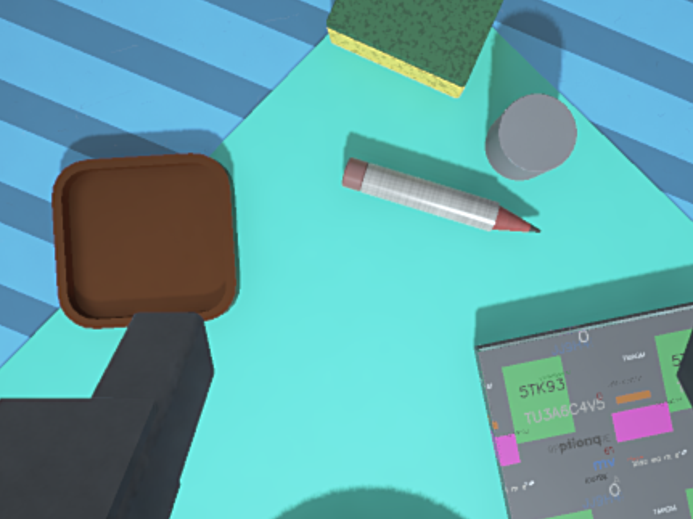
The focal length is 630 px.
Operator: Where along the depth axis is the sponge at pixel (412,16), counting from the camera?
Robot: 34.4 centimetres
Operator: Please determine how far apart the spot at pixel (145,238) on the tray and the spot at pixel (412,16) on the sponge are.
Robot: 20.3 centimetres
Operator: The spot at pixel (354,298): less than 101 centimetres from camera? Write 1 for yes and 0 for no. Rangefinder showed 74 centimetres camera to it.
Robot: 1
